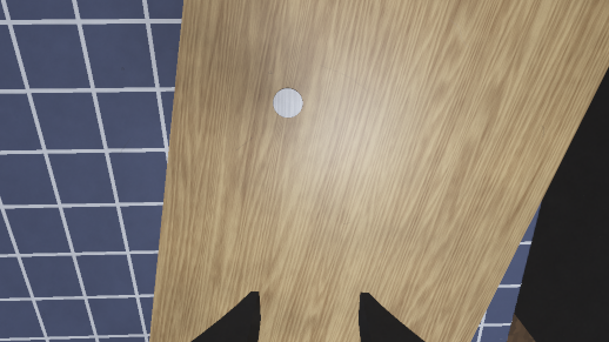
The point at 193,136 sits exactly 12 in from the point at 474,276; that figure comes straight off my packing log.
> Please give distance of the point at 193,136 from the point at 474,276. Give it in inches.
12
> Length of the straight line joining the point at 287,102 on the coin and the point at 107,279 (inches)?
9.8
